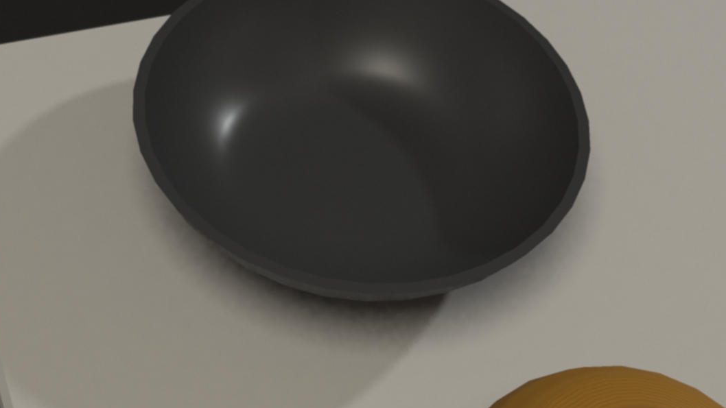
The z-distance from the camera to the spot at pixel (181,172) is 34.9 centimetres.
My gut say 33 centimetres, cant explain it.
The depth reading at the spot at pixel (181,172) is 34.9 centimetres.
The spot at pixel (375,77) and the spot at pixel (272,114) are 3.3 centimetres apart.
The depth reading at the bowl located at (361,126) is 38.4 centimetres.
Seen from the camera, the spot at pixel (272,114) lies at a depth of 38.3 centimetres.
